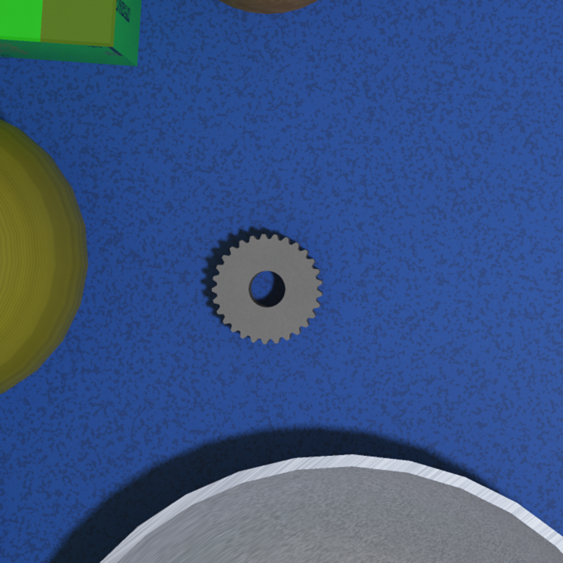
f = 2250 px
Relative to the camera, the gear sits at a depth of 60.1 cm.
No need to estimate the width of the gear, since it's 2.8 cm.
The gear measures 2.8 cm across.
